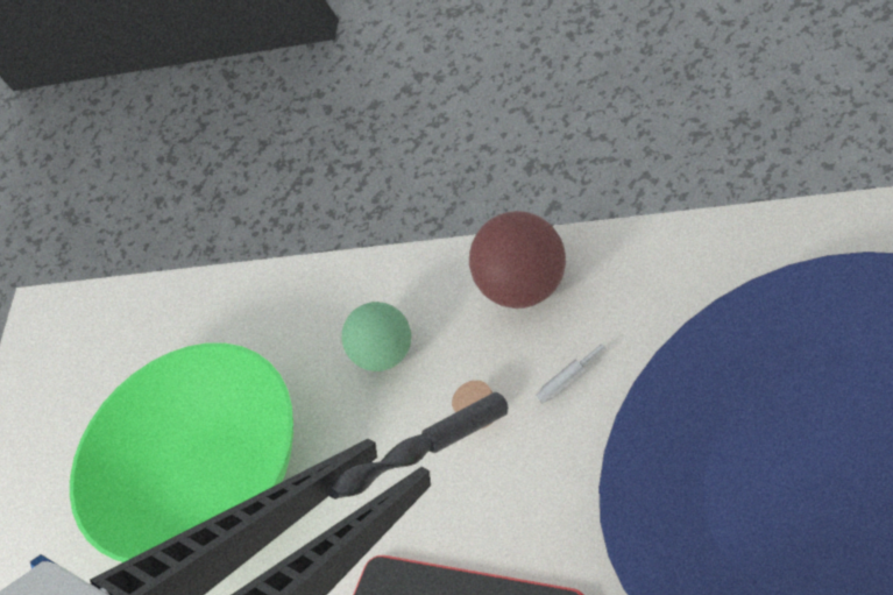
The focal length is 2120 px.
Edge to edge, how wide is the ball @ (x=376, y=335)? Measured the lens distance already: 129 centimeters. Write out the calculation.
Distance ~ 129.0 cm (from the question)
Edge pixels: (342, 336), (410, 336)
Size in the image = 410 - 342 = 68 px
Real size = distance * size in the image / focal length = 129.0 * 68 / 2120 = 4.1 cm
